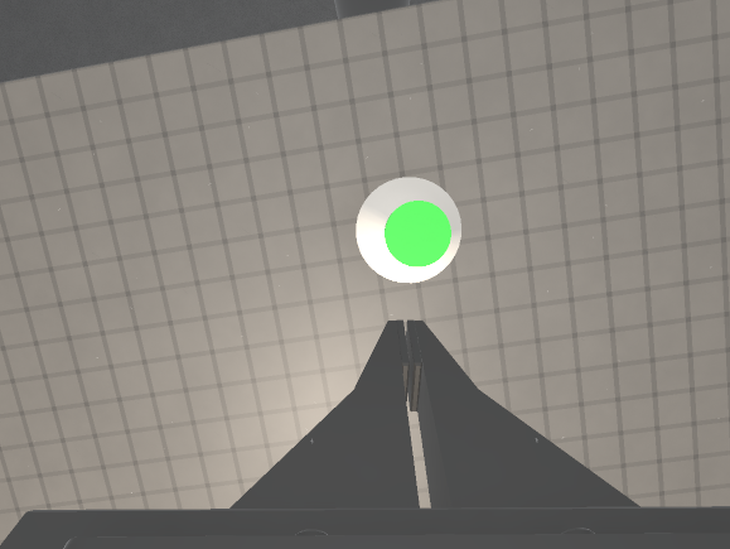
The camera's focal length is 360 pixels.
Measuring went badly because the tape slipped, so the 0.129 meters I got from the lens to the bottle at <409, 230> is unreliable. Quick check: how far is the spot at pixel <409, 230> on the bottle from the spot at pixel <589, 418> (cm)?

From the spot at pixel <409, 230> on the bottle to the spot at pixel <589, 418> it is 33.1cm.

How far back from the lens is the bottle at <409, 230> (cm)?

The z-distance from the camera to the bottle at <409, 230> is 16cm.

